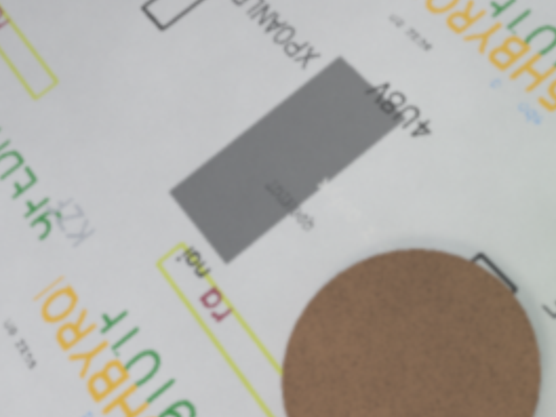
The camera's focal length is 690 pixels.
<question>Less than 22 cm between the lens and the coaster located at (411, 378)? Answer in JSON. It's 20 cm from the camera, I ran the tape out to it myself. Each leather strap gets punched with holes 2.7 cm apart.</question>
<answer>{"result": true}</answer>
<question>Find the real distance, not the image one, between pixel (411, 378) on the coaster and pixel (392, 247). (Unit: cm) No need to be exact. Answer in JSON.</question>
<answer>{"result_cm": 5}</answer>
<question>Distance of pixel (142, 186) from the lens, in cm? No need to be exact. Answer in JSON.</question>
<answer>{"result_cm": 27}</answer>
